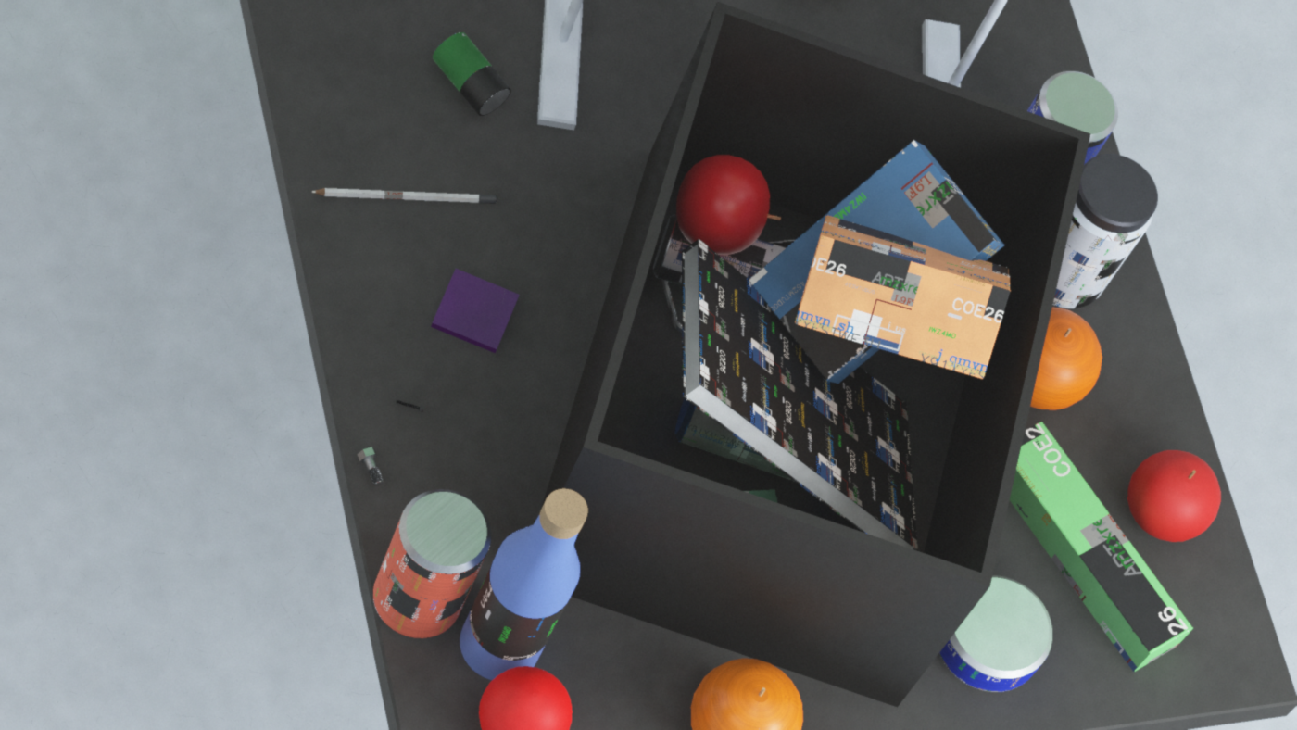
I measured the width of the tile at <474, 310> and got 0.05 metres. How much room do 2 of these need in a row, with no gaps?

0.1 metres

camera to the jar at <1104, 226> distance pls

Around 2.5 metres

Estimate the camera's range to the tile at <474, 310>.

Around 2.48 metres

